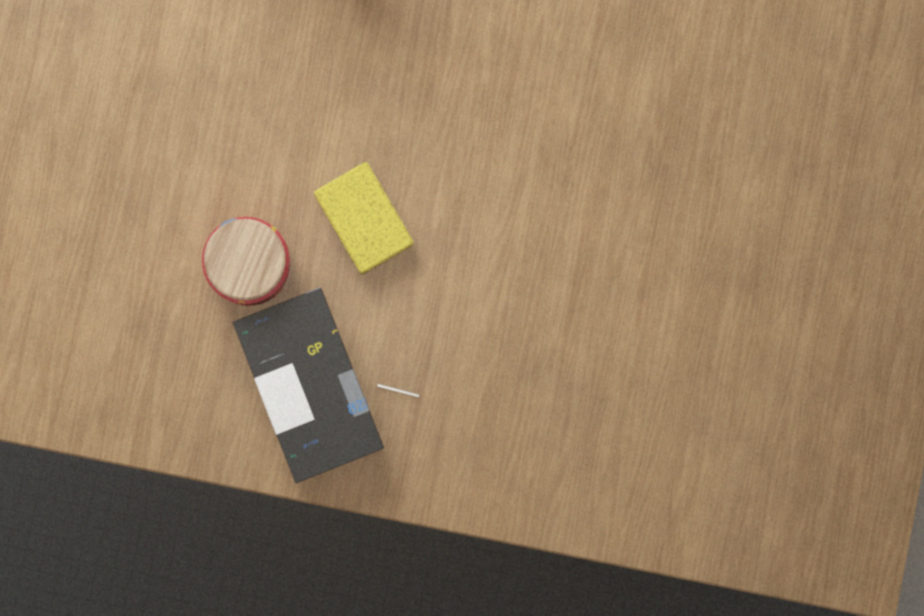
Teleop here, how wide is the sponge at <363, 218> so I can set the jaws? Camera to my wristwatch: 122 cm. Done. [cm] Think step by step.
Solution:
Depth ≈ 282.7 cm
Edge pixels: (337, 233), (390, 202)
Span in the image = √((390 - 337)² + (233 - 202)²) = 61 px
Focal length ≈ 2910 px
True span = depth × span in the image / focal length = 282.7 × 61 / 2910 = 5.9 cm
